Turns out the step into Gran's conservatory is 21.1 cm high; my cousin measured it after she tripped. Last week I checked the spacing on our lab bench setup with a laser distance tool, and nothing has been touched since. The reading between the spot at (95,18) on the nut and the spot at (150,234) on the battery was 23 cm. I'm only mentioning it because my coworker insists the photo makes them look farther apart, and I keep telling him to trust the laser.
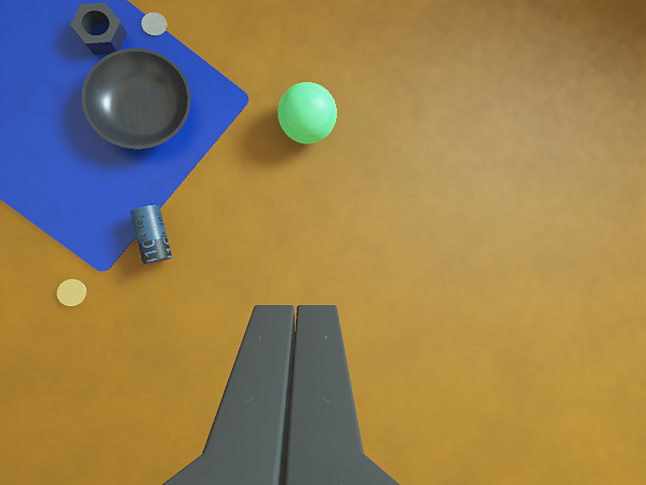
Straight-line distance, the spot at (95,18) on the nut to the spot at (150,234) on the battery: 23 cm.
